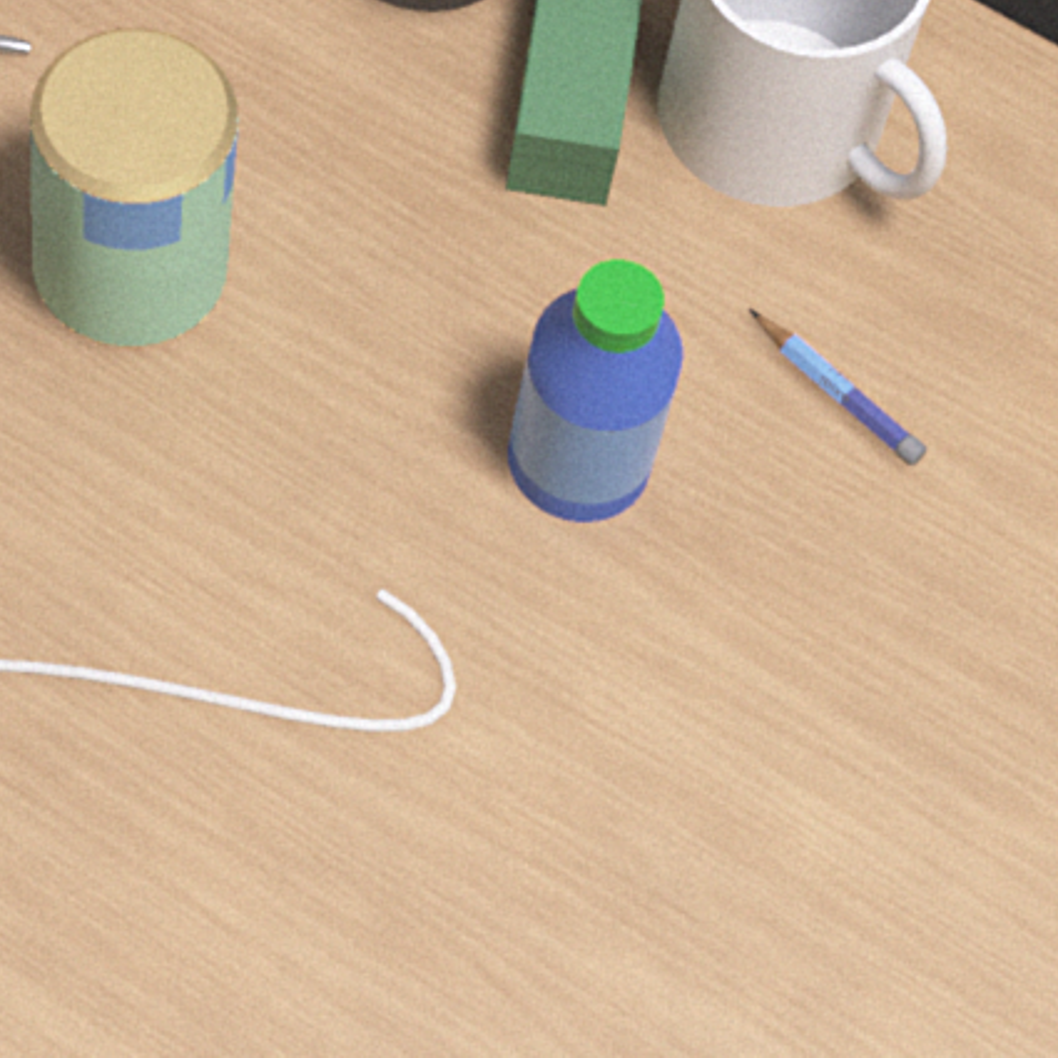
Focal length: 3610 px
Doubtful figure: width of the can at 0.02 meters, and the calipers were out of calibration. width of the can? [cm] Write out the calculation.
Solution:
Distance ≈ 128.6 cm
Opposite edges: (33, 187), (232, 187)
Size in the image = 232 − 33 = 199 px
Physical size = distance × size in the image ÷ focal length = 128.6 × 199 ÷ 3610 = 7.1 cm
